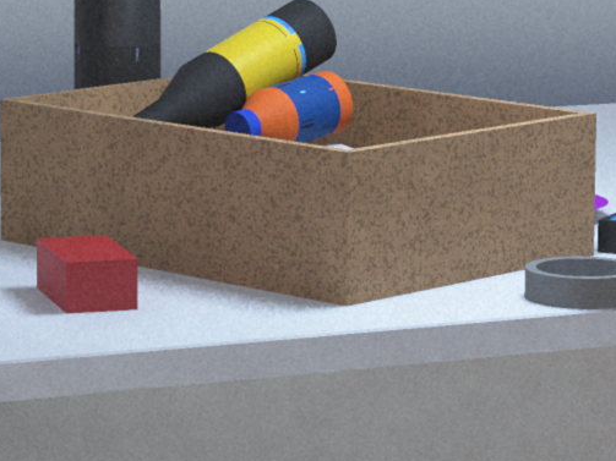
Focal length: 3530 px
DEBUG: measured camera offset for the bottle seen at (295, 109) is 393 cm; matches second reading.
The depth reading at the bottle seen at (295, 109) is 393 cm.
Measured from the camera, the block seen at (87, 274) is 358 cm away.
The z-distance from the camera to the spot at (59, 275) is 361 cm.
